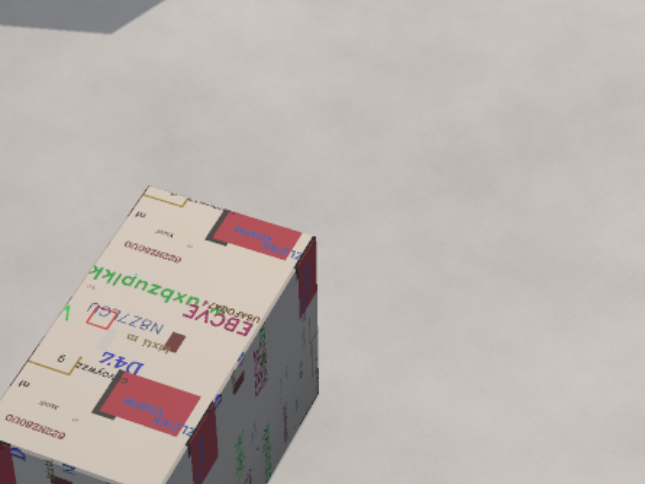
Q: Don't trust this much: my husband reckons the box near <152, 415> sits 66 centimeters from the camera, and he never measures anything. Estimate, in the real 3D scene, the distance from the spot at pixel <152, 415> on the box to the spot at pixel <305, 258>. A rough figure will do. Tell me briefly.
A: About 8 centimeters, straight-line.
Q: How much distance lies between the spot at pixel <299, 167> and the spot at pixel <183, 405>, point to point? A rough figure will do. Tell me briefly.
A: Approximately 19 centimeters.
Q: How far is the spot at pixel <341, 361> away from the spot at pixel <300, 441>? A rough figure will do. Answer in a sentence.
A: My estimate is 4 centimeters.
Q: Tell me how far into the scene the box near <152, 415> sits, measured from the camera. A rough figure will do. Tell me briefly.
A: Depth: 65 centimeters.
